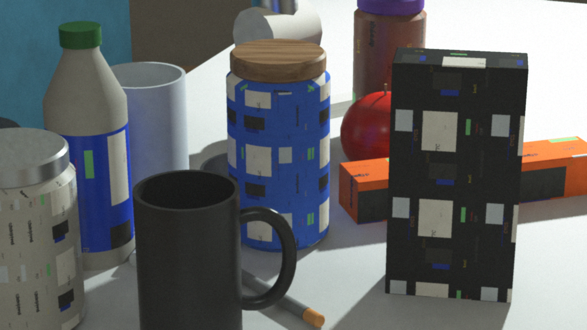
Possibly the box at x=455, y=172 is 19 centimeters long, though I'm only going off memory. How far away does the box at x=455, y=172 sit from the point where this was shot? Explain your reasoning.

Physical span ≈ 17.7 cm
Endpoints: (449, 297), (461, 49)
Apparent span = √((461 − 449)² + (297 − 49)²) = 248 px
Focal length ≈ 1180 px
Distance from the camera = focal length × physical span ÷ apparent span = 1180 × 17.7 ÷ 248 = 84.2 cm
